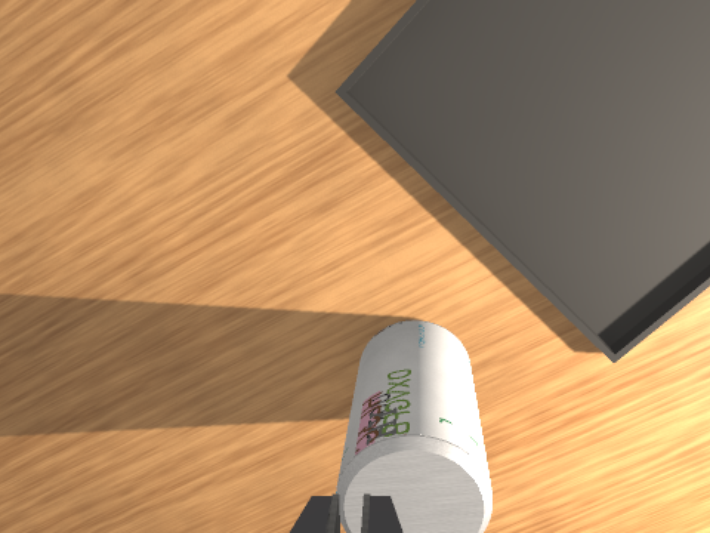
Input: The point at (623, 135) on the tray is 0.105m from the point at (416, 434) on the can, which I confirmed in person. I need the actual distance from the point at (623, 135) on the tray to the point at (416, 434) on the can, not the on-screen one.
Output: 0.105m
